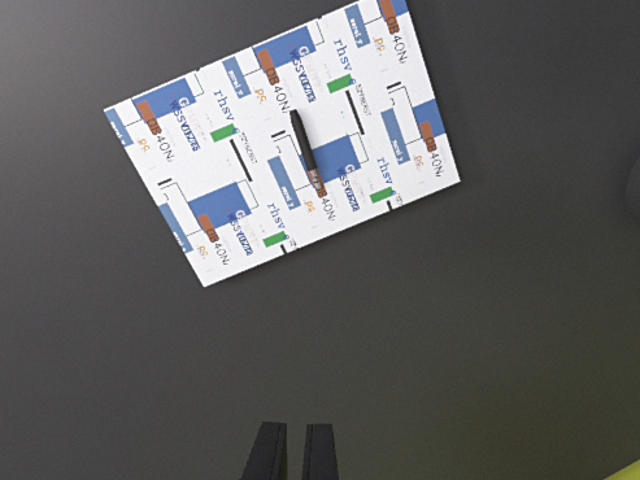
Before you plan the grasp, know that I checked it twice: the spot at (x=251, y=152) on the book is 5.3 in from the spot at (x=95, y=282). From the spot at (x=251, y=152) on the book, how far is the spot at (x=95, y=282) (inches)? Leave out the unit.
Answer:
5.3
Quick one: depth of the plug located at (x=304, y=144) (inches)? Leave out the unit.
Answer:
10.6
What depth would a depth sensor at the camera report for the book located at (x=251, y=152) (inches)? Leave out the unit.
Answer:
10.8
